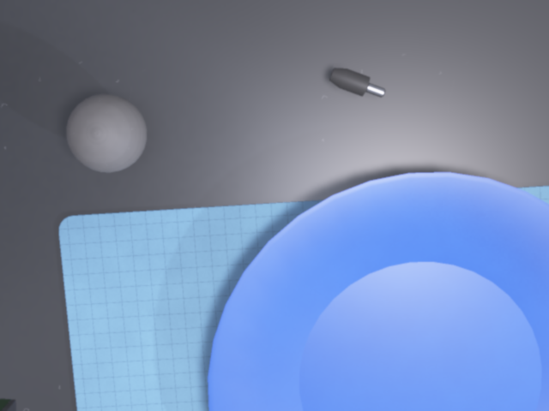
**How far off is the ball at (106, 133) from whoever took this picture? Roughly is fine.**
30 cm

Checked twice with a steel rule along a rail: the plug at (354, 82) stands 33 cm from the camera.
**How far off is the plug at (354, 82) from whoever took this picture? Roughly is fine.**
33 cm

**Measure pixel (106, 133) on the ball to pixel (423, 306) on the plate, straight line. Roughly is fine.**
20 cm

